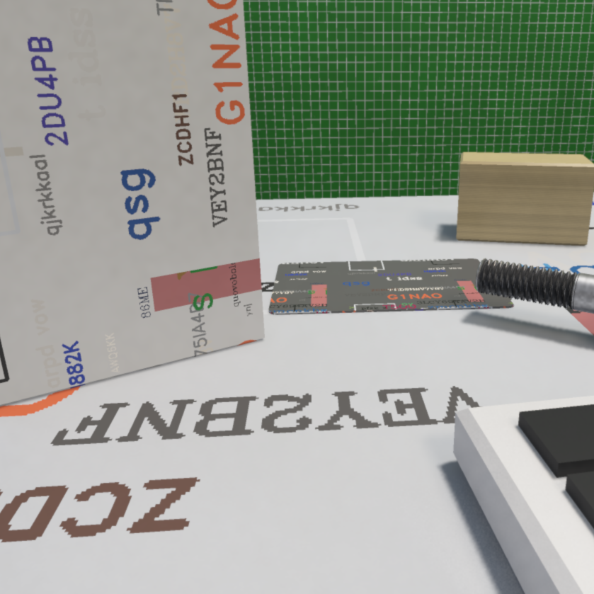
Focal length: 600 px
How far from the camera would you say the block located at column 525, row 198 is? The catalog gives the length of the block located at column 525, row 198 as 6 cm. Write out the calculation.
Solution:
Real size = 6.0 cm (from the question)
Opposite edges: (458, 194), (592, 200)
Apparent size = sqrt((592 - 458)^2 + (200 - 194)^2) = 134 px
Distance = focal length * real size / apparent size = 600 * 6.0 / 134 = 26.9 cm
